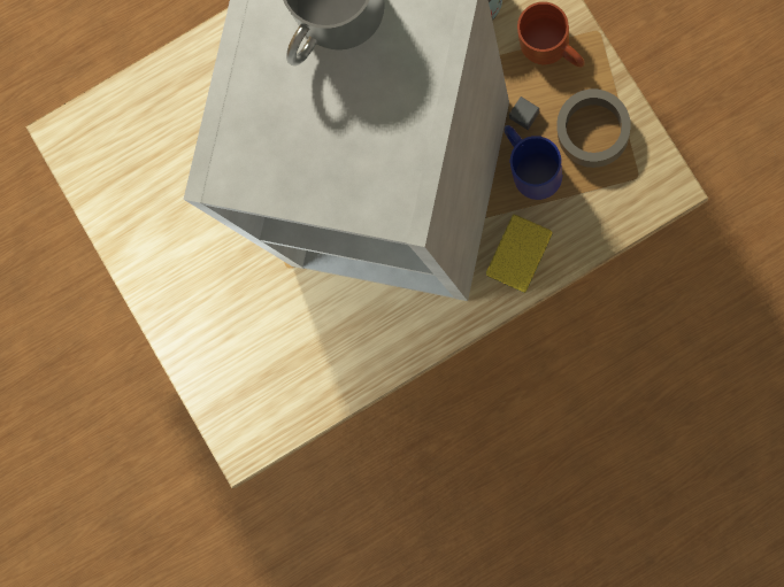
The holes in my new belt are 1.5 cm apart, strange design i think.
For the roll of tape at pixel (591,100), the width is 10 cm.
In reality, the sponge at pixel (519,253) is 6 cm wide.
